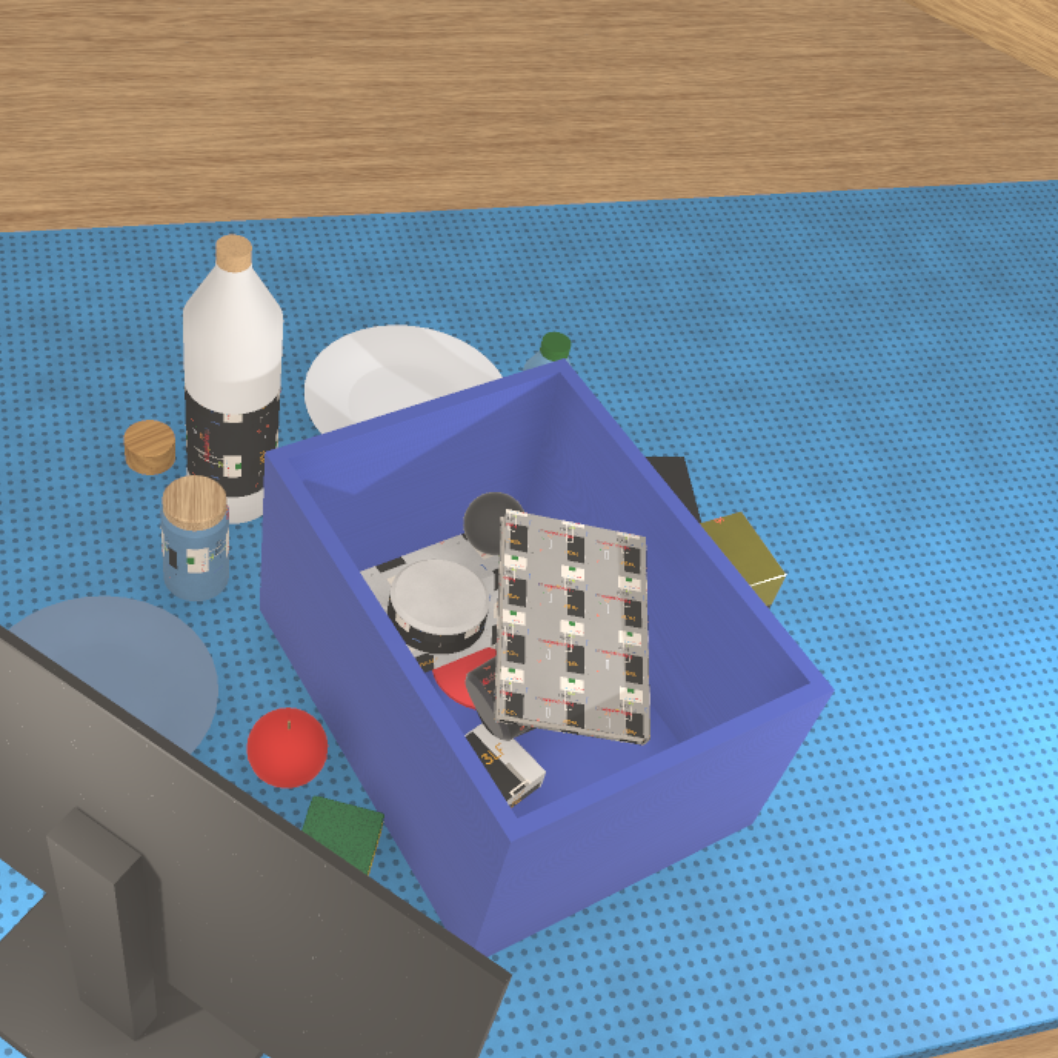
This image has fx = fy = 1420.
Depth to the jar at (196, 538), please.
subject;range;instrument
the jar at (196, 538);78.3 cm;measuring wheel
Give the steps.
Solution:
Distance from the camera = 78.3 cm (your figure)
Answer: 78.3 cm
